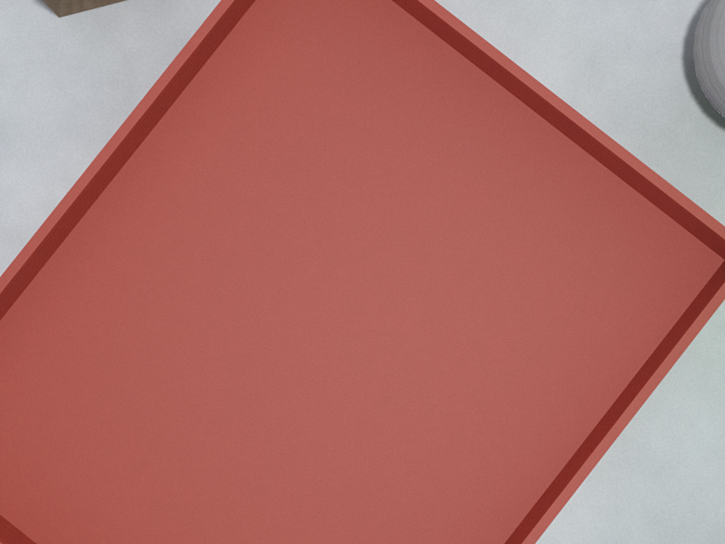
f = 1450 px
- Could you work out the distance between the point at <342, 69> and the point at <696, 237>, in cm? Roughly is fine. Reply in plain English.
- The distance from the point at <342, 69> to the point at <696, 237> is 13 cm.
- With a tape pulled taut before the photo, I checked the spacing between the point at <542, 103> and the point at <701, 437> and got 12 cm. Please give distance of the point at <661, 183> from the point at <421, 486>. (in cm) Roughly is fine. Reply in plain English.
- The 3D distance between the point at <661, 183> and the point at <421, 486> comes to 12 cm.
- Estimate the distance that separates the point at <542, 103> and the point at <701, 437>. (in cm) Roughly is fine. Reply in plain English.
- Measured point to point, the point at <542, 103> and the point at <701, 437> are 12 cm apart.
